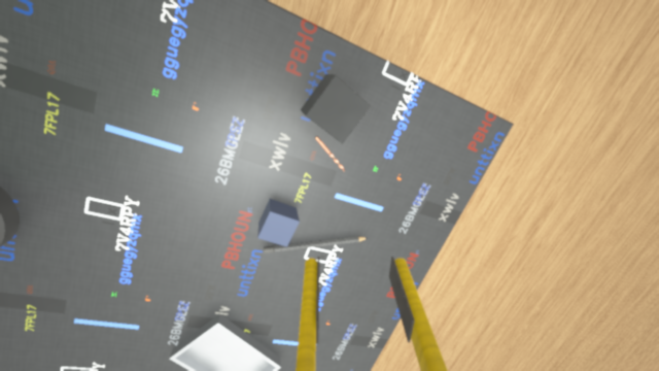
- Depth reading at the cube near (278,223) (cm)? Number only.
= 29.2
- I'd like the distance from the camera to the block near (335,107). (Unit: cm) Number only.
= 25
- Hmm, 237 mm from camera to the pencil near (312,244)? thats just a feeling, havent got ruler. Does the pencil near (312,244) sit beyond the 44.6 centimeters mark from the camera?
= No
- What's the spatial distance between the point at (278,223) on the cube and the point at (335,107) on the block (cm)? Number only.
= 12.9
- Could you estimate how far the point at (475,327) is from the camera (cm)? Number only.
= 164.8
